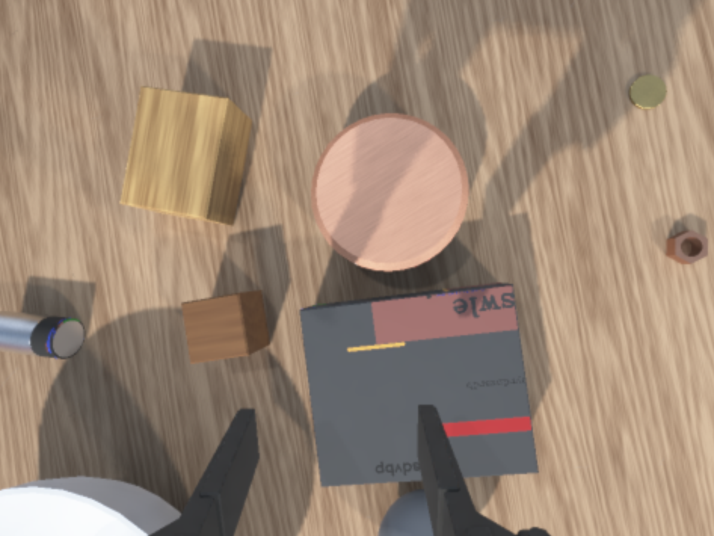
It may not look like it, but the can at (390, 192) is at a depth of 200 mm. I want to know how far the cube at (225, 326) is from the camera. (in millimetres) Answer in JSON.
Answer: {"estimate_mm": 211}
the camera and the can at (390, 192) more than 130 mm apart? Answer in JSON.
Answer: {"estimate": true}
